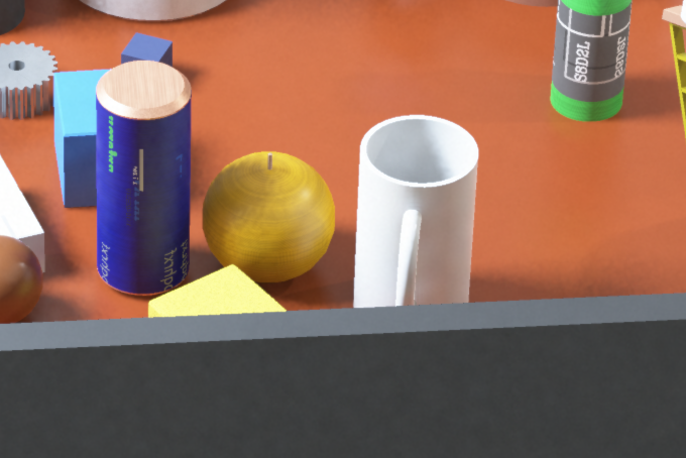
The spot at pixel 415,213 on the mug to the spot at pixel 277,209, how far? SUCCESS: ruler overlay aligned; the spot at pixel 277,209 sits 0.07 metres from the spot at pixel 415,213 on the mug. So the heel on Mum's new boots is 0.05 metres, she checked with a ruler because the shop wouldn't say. I get 0.07 metres.
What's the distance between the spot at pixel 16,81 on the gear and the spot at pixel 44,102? 0.02 metres
